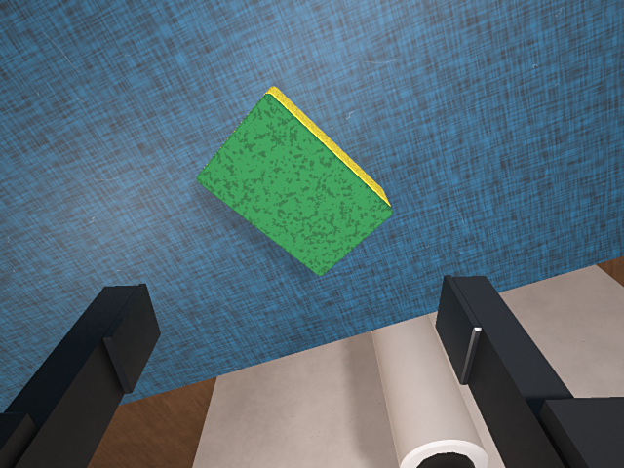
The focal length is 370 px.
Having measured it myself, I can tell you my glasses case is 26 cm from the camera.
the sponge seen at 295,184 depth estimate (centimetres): 21
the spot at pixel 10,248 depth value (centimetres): 28
